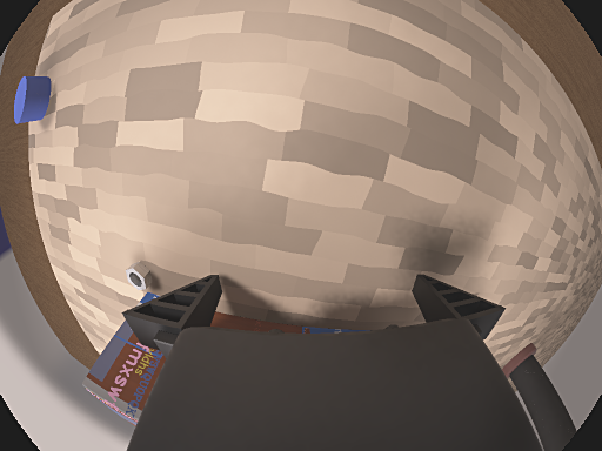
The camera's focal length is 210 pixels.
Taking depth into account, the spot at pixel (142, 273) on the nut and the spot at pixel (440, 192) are 174 mm apart.
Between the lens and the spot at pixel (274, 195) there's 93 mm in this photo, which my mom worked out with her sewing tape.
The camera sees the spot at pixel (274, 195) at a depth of 93 mm.
